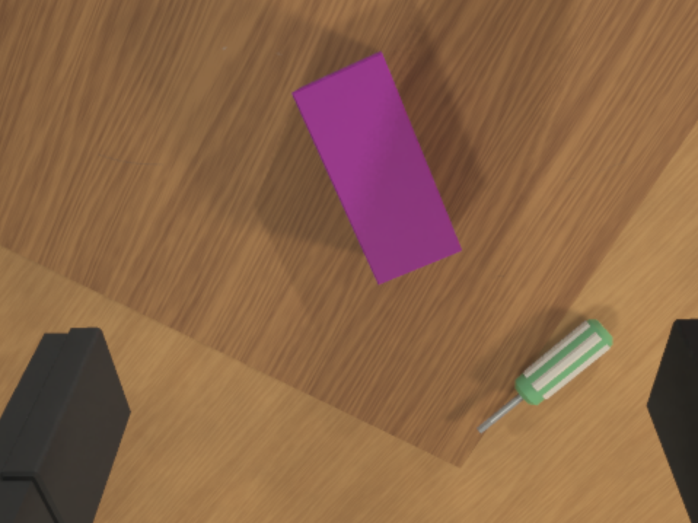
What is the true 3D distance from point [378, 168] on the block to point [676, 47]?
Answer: around 176 mm
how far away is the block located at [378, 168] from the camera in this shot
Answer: around 355 mm
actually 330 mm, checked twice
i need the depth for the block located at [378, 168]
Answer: 330 mm
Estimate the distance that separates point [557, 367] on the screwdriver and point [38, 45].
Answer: around 314 mm
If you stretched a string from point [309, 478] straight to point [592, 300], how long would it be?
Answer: around 198 mm
